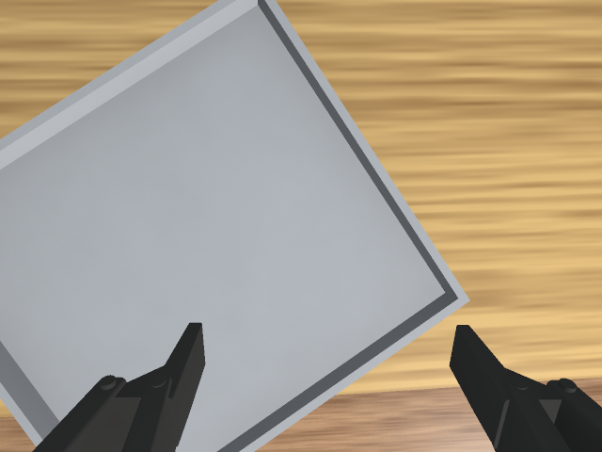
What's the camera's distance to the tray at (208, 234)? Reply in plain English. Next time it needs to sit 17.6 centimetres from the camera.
Roughly 19.6 centimetres.
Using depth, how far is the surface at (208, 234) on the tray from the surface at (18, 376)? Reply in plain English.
About 11.3 centimetres, straight-line.
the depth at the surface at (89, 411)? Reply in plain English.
Maybe 10.7 centimetres.
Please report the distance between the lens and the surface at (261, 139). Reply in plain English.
19.7 centimetres from the camera.
